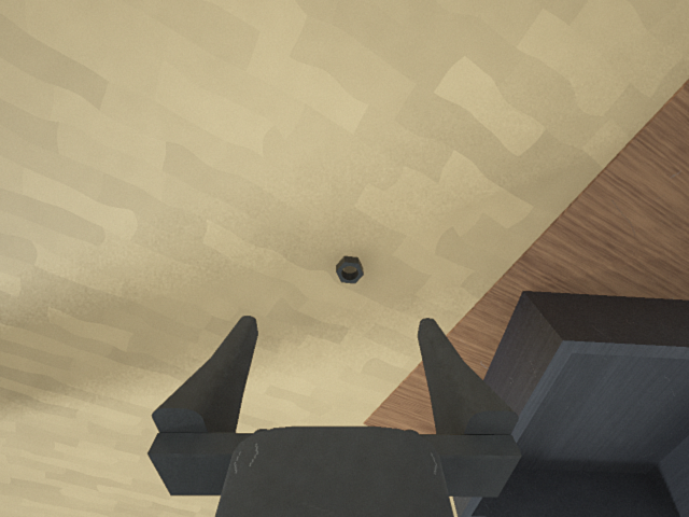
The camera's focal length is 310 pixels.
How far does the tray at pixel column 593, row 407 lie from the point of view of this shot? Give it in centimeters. 22.3 centimeters
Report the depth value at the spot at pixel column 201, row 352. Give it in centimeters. 20.4 centimeters
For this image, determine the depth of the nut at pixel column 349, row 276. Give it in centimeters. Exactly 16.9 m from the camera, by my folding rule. It looks closer to 16.9 centimeters, so I'd double-check that 16.9 m.
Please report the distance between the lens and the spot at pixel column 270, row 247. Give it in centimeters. 16.3 centimeters
